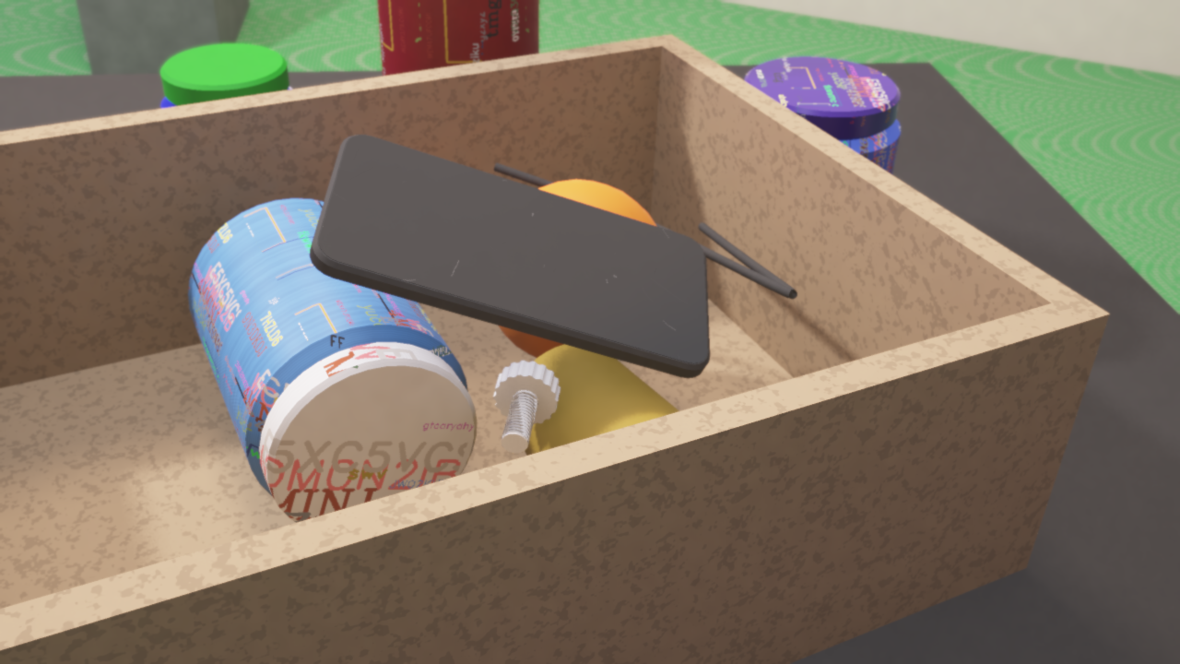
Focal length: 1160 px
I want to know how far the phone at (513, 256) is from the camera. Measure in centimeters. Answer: about 43 centimetres
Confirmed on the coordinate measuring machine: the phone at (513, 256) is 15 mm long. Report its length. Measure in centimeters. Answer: Roughly 15 centimetres. The 15 mm figure must have the wrong number or unit.
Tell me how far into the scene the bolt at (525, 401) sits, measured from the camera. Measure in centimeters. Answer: about 43 centimetres
